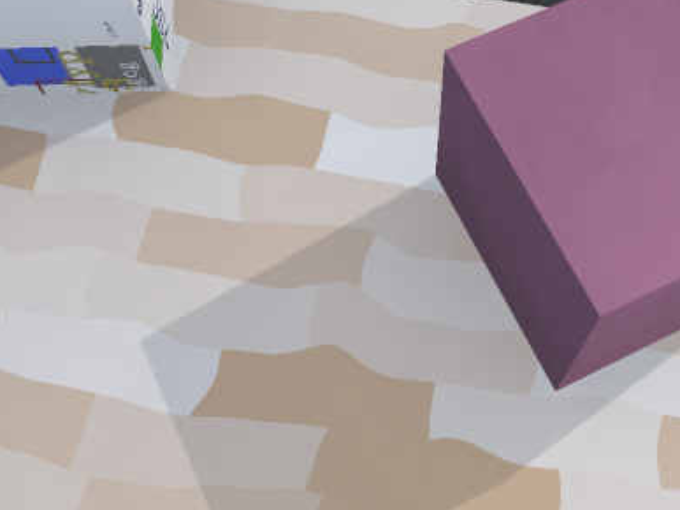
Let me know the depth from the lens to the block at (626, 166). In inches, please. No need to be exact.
7 inches
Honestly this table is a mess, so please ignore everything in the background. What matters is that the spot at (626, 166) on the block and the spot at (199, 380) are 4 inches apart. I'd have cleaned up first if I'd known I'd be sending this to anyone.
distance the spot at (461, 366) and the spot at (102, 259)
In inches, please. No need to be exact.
3 inches
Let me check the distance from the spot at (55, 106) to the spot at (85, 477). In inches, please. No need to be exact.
4 inches
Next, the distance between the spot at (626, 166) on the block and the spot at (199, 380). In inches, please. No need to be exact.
4 inches
